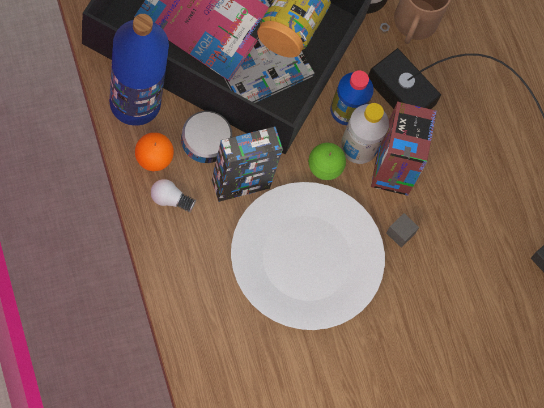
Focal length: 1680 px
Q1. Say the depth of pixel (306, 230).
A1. 2.81 m

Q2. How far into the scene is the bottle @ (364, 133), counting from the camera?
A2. 2.76 m

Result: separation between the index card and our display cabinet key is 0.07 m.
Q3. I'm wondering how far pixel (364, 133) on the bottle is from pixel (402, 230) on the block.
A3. 0.18 m

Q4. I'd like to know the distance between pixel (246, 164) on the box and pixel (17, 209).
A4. 0.87 m

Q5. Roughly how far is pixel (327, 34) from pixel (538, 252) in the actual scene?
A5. 0.53 m

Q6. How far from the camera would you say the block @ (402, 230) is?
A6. 2.8 m

